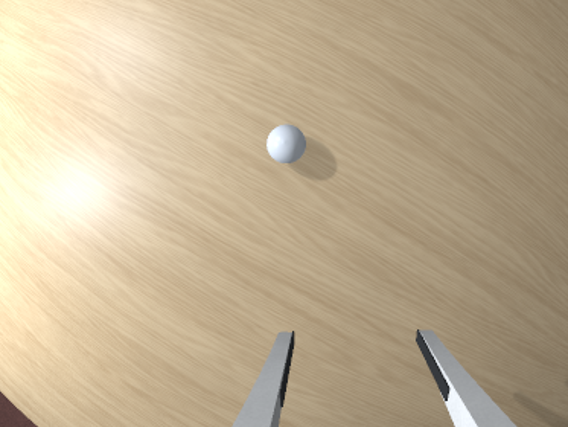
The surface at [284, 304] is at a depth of 24.5cm.
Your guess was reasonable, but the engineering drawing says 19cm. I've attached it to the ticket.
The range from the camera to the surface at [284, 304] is 19cm.
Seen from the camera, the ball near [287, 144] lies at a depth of 15.9cm.
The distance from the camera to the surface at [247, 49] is 17.5cm.
